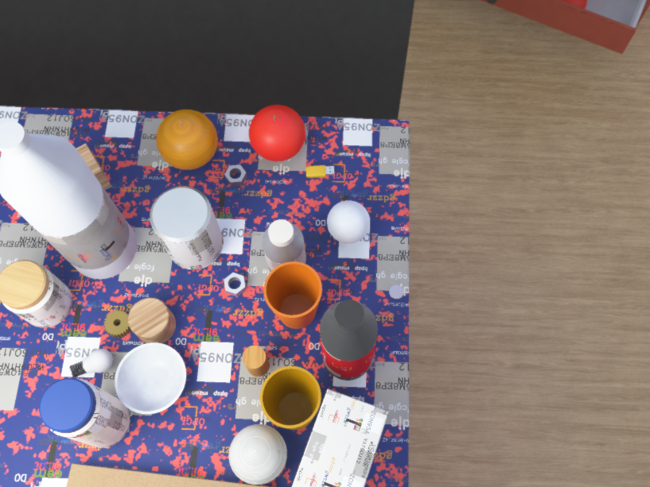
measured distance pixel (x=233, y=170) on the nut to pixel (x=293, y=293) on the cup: 20 centimeters
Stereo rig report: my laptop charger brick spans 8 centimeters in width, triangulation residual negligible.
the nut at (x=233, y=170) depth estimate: 103 centimeters
